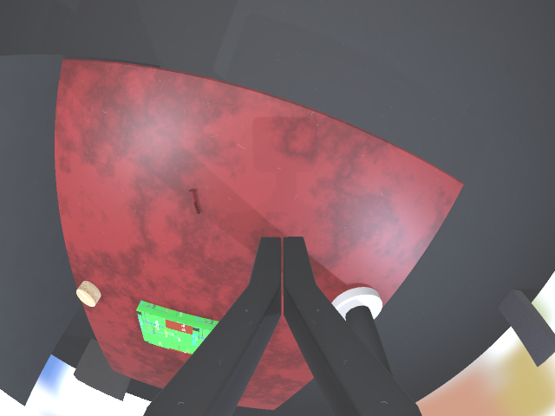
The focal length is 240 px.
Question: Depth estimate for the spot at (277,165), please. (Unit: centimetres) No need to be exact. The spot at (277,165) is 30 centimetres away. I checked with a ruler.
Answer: 30 centimetres

